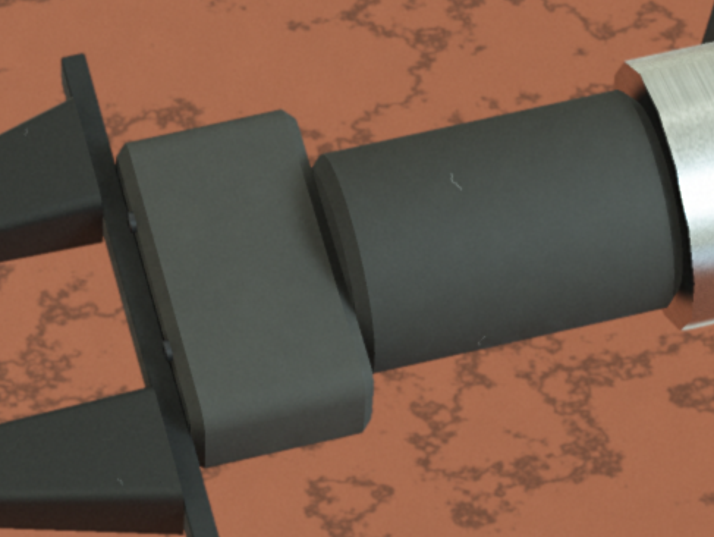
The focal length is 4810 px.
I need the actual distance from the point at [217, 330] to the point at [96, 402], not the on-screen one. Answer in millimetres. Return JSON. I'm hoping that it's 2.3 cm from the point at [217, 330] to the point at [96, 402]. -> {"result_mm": 32}
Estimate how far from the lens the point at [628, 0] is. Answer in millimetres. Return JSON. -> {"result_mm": 2882}
